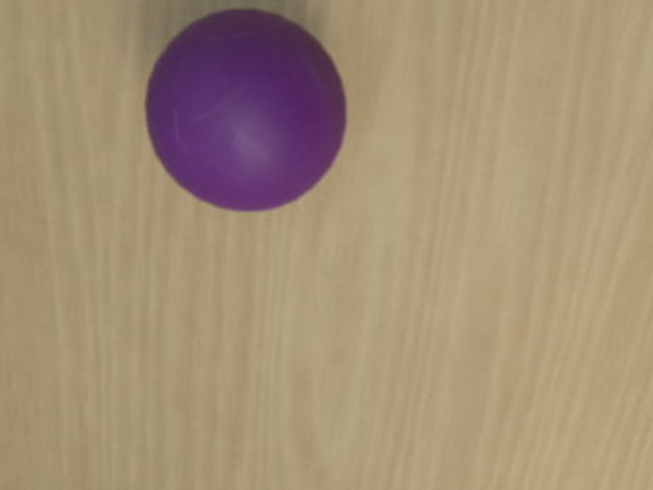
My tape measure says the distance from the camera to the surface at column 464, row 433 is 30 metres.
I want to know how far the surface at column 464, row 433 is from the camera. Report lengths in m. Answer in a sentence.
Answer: 30 metres can't be right. It looks like about 0.25 metres.
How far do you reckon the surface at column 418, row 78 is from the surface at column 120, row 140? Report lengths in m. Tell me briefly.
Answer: Approximately 0.073 metres.
